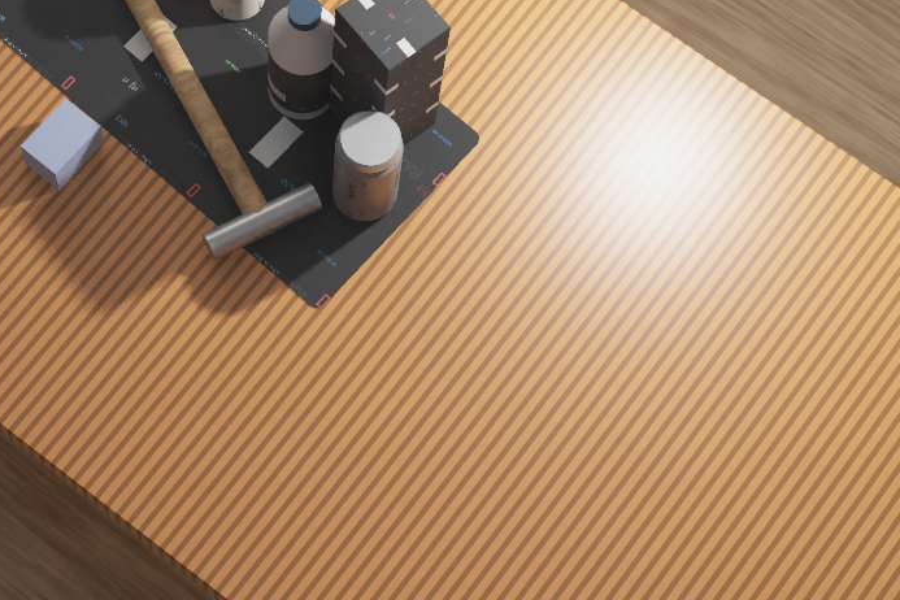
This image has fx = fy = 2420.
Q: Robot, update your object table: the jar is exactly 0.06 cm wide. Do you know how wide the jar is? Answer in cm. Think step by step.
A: 0.06 cm can't be right, so I'll go by the picture.
Depth ≈ 212.6 cm
Opposite edges: (333, 162), (401, 168)
Size in pixels = √((401 − 333)² + (168 − 162)²) = 68 px
Real size = depth × size in pixels / focal length = 212.6 × 68 / 2420 = 6.0 cm
